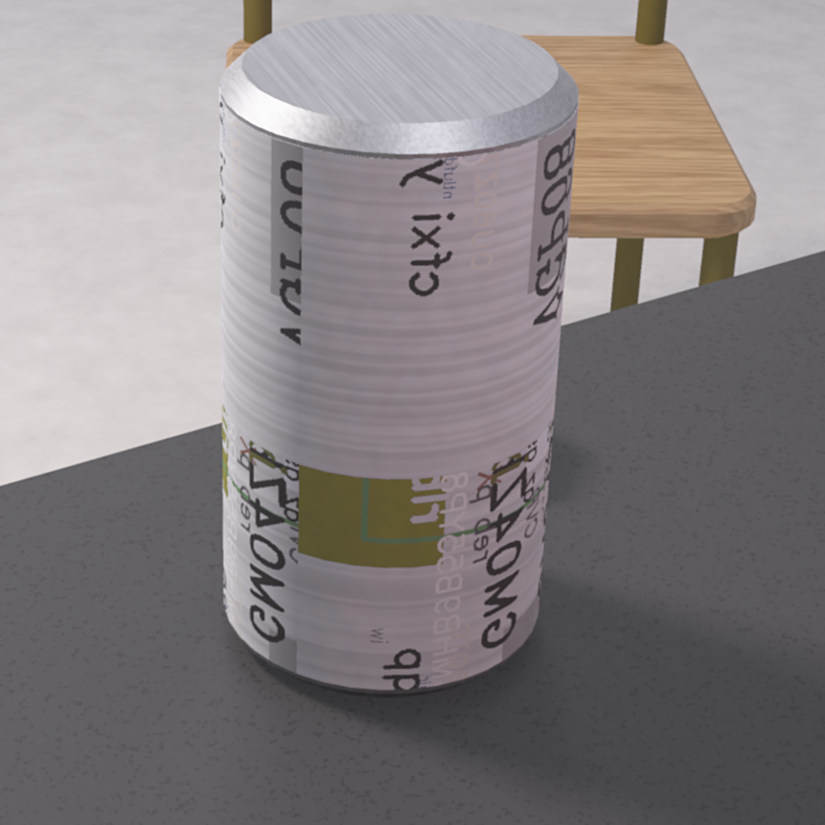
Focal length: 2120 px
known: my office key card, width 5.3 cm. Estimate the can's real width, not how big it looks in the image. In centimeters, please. 6.4 cm
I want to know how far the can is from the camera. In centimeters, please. 38 cm
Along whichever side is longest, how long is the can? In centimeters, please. 13.3 cm
